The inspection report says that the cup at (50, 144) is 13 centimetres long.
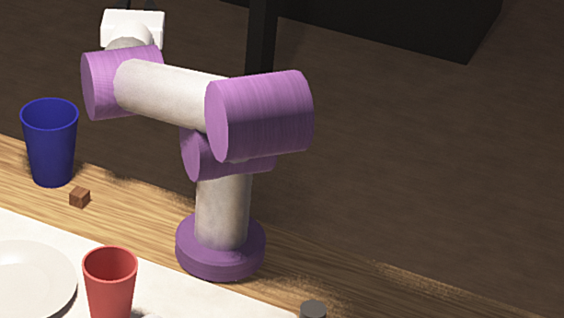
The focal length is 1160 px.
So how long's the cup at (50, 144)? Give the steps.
Actual size ≈ 13.0 cm (given)
No estimate is needed, so the answer is 13.0 cm.
